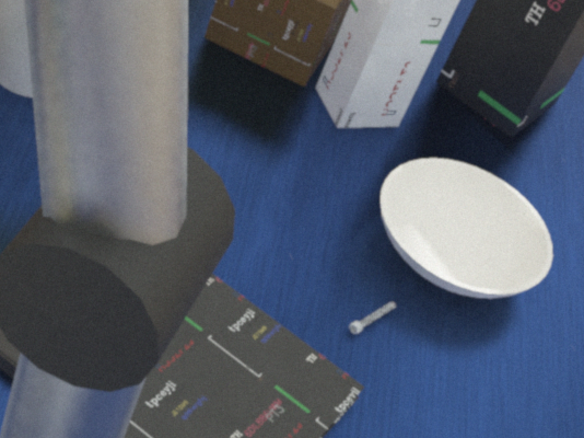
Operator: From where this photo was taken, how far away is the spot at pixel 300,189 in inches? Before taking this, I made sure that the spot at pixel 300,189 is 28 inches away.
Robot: The camera sees the spot at pixel 300,189 at a depth of 28 inches.
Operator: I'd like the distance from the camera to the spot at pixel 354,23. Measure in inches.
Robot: Along the camera's viewing axis, the spot at pixel 354,23 is 28.9 inches out.
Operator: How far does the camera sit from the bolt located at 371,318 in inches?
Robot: The distance from the camera to the bolt located at 371,318 is 25.6 inches.
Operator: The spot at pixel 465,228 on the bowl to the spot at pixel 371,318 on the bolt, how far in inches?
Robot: Measured in 3D, the distance from the spot at pixel 465,228 on the bowl to the spot at pixel 371,318 on the bolt is 4.2 inches.
